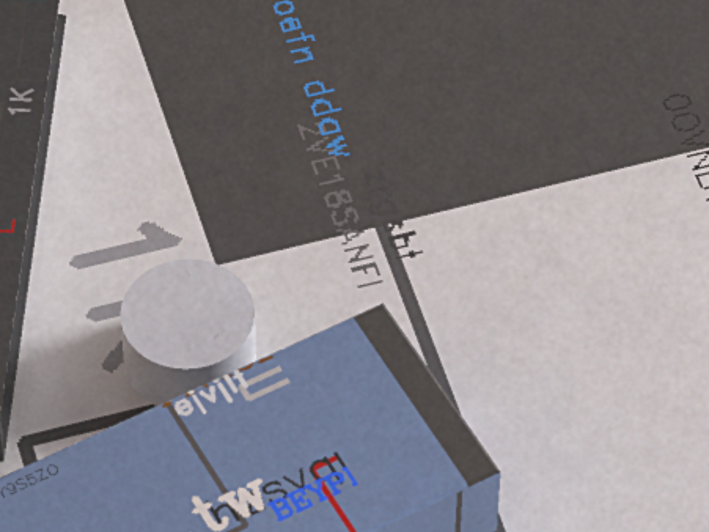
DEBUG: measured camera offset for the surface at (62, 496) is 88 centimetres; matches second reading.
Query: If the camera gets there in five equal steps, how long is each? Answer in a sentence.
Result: It works out to 17.6 centimetres.
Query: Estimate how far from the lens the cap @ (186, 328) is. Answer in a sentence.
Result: The camera depth at the cap @ (186, 328) is 93.8 centimetres.
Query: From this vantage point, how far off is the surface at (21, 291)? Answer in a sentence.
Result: The range from the camera to the surface at (21, 291) is 96.6 centimetres.
